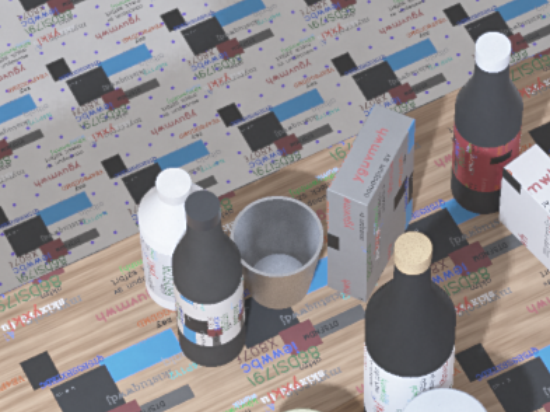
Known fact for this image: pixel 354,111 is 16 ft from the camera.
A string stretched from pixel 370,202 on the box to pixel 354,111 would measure 5 ft.
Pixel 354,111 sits 16 ft from the camera.
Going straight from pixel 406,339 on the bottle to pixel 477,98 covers 1.1 ft.
